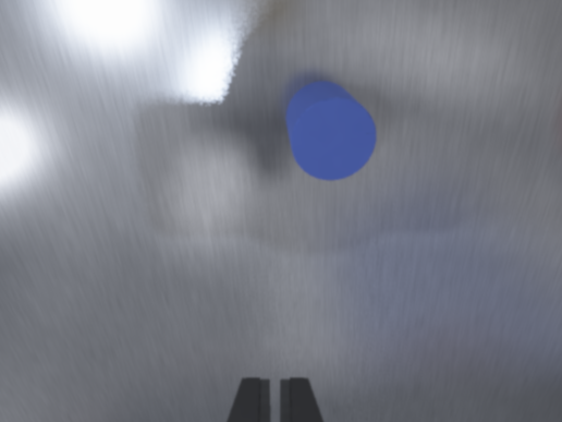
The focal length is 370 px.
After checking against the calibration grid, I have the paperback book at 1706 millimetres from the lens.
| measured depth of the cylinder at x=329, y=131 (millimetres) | 110 |
